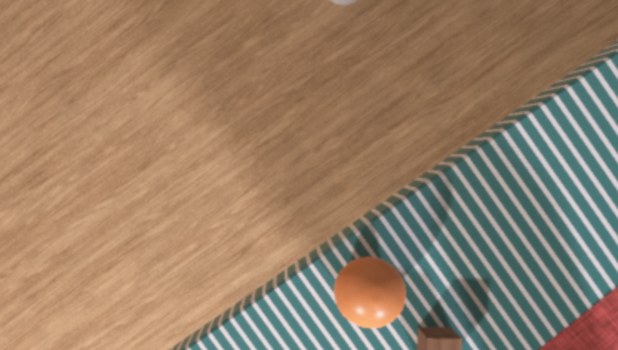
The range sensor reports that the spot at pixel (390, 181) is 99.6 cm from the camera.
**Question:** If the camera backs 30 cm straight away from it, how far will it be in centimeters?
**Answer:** 129.6 cm

